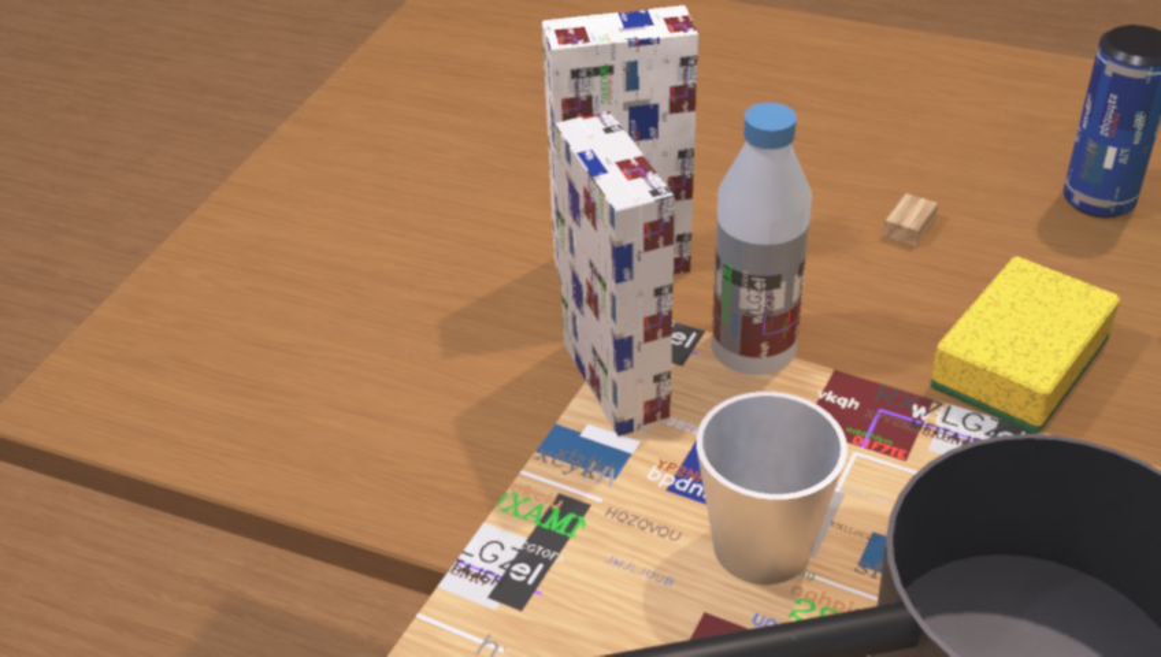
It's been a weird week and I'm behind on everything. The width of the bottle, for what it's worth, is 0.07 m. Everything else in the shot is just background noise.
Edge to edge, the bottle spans 0.07 m.
